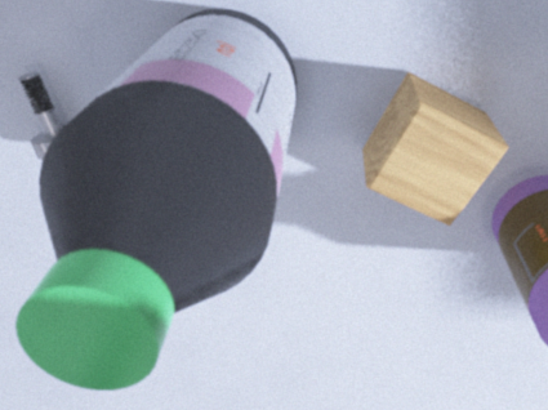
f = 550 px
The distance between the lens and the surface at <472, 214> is 29.7 cm.
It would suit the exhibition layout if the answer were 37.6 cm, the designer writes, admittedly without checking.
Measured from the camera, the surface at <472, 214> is 29.7 cm away.
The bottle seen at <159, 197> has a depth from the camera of 13.7 cm.
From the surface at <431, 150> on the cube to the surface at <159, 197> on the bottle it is 13.7 cm.
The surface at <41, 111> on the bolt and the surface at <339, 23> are 14.5 cm apart.
